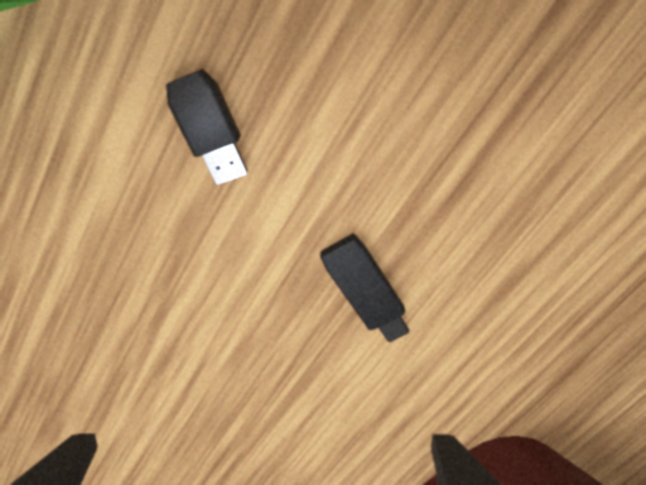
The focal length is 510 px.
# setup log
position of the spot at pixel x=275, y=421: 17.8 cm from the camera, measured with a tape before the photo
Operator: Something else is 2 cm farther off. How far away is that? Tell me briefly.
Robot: Going by the figure you gave, it's 19.8 cm.
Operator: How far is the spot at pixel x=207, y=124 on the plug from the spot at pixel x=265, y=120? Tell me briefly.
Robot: 1.5 cm
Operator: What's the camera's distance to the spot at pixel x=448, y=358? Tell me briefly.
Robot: 16.6 cm.
